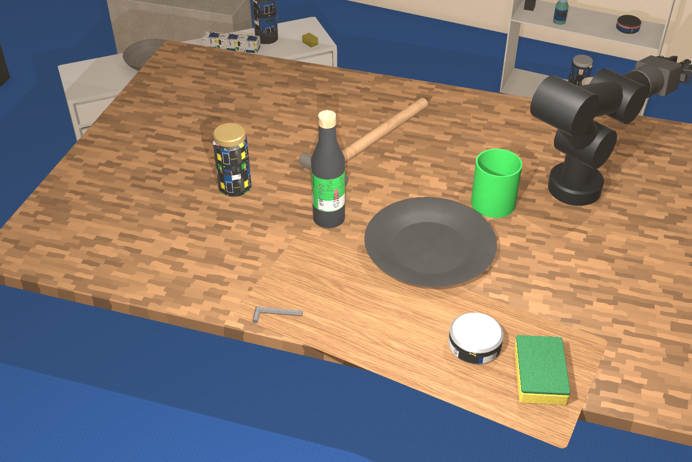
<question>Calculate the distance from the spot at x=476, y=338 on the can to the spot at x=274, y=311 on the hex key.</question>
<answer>1.1 ft.</answer>
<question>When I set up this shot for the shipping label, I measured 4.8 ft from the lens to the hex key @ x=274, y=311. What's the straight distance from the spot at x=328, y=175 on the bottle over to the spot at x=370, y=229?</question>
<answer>0.4 ft.</answer>
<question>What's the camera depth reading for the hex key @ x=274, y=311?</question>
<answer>4.8 ft.</answer>
